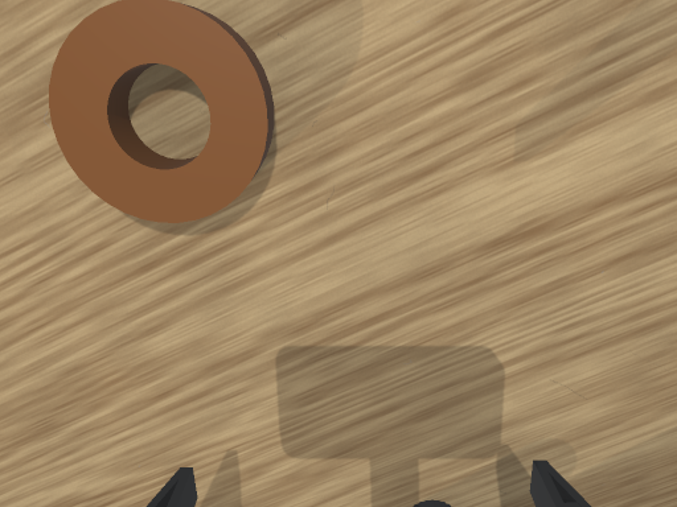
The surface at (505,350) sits 230mm from the camera.
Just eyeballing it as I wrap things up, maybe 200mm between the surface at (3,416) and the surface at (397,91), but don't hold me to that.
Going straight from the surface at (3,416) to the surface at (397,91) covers 208mm.
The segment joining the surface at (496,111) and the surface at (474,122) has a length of 8mm.
